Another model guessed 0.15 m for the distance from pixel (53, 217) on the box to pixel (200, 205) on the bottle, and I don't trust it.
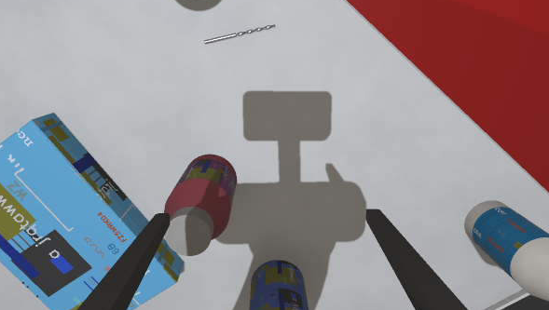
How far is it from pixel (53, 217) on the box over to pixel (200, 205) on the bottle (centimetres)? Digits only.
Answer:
15.1
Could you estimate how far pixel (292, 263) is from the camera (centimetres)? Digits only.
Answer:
36.7
